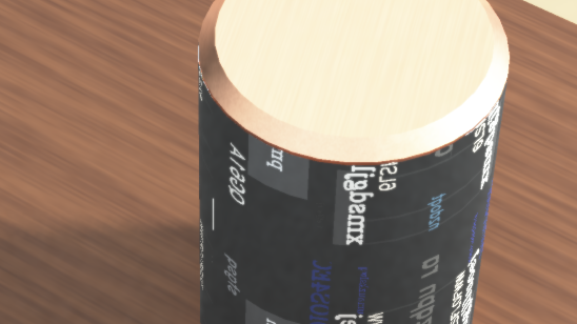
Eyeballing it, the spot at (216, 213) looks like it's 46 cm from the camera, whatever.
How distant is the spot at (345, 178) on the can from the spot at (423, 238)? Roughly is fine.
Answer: 3 cm
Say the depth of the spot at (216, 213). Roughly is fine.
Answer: 52 cm
